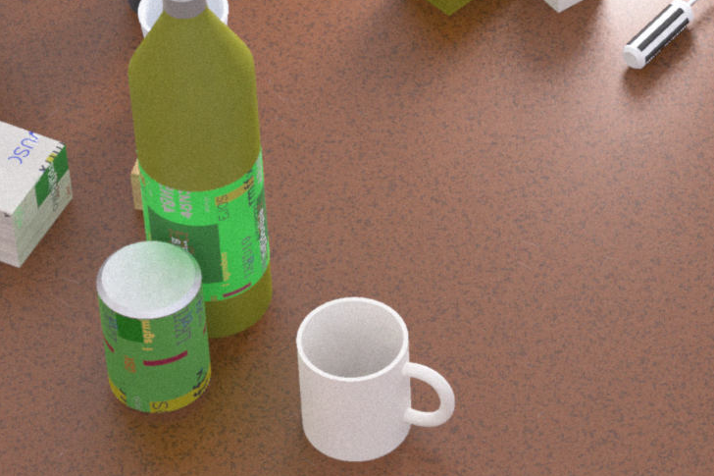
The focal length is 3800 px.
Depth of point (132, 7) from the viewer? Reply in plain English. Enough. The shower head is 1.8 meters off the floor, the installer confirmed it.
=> Roughly 3.02 meters from the viewpoint.
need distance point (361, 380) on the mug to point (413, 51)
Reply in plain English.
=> ~0.42 meters
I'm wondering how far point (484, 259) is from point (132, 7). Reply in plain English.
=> Around 0.39 meters, point to point.
